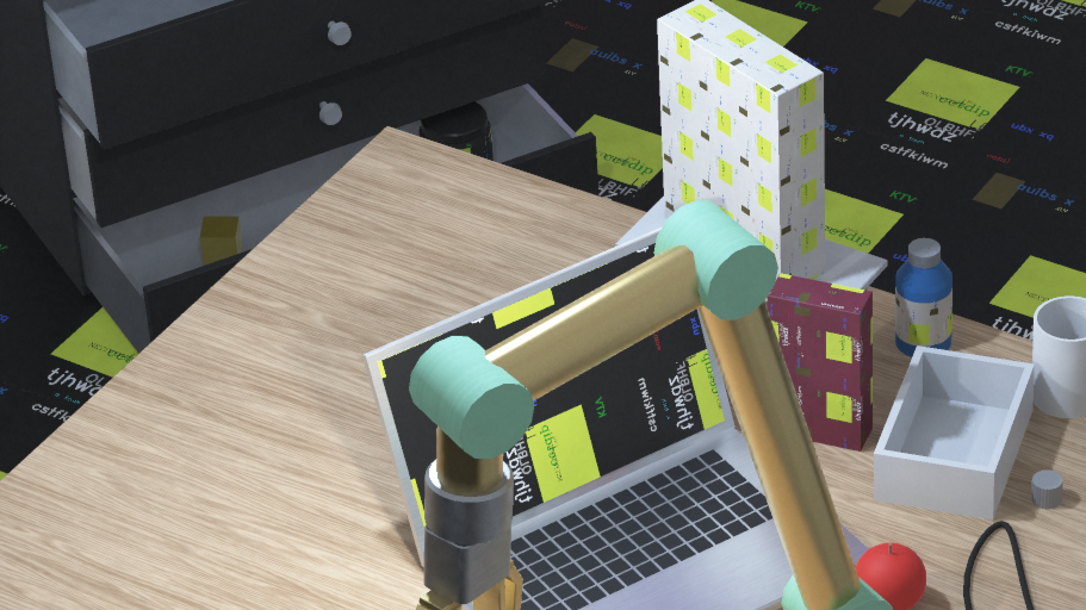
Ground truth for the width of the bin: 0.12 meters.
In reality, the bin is 0.12 meters wide.
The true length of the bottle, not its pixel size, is 0.1 meters.
